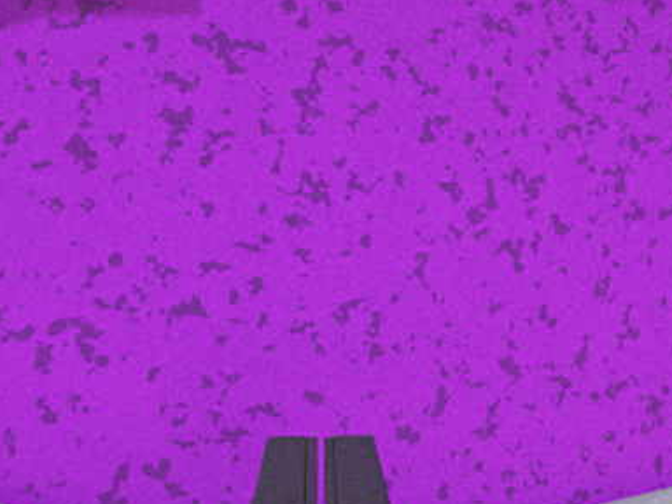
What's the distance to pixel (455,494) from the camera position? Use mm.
Approximately 140 millimetres.
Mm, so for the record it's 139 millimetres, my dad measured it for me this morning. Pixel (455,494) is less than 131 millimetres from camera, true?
No.
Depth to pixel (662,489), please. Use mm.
Approximately 157 millimetres.
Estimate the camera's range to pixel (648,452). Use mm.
Approximately 156 millimetres.
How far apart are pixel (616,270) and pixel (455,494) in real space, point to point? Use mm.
Approximately 63 millimetres.
